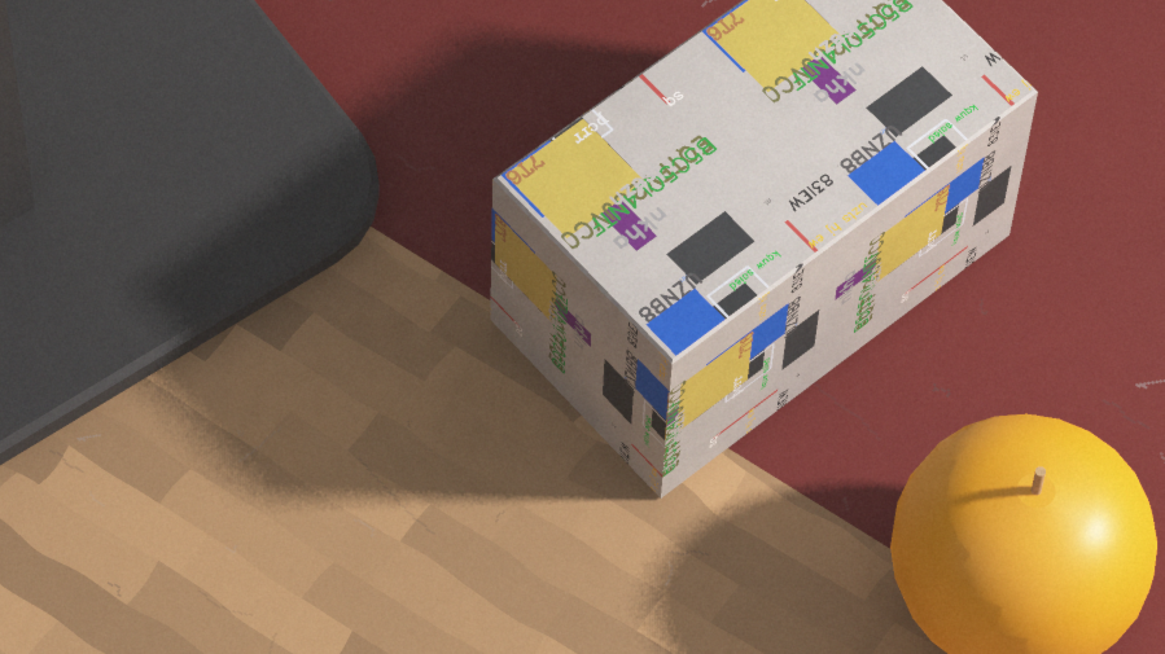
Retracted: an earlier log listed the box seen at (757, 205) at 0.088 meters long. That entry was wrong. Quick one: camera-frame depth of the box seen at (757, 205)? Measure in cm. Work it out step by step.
Physical size: about 14.1 cm
Edges: (537, 368), (977, 35)
Size in the image = sqrt((977 - 537)^2 + (368 - 35)^2) = 552 px
Focal length: about 4880 px
Distance = focal length * physical size / size in the image = 4880 * 14.1 / 552 = 124.7 cm
